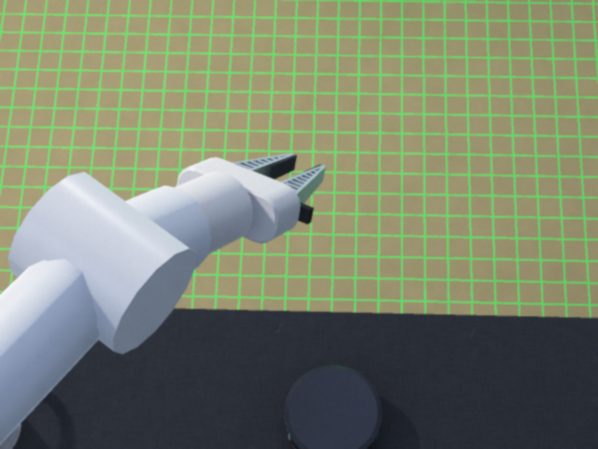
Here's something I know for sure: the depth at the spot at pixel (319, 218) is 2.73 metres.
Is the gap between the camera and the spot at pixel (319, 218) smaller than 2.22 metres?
no
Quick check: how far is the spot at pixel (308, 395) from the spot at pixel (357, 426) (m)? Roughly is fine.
It comes to 0.07 metres.
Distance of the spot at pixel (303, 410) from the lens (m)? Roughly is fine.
The camera is 1.4 metres from the spot at pixel (303, 410).
